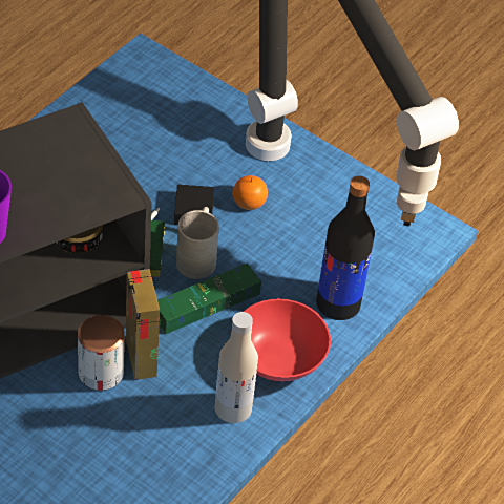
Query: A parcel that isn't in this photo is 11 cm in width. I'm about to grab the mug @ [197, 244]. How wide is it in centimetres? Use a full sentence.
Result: The width across the mug @ [197, 244] works out to 7 cm.
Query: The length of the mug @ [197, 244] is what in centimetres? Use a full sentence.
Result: The span of the mug @ [197, 244] along its longest direction is 12 cm.
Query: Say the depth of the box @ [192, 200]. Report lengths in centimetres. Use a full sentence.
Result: Relative to the camera, the box @ [192, 200] sits at a depth of 280 cm.
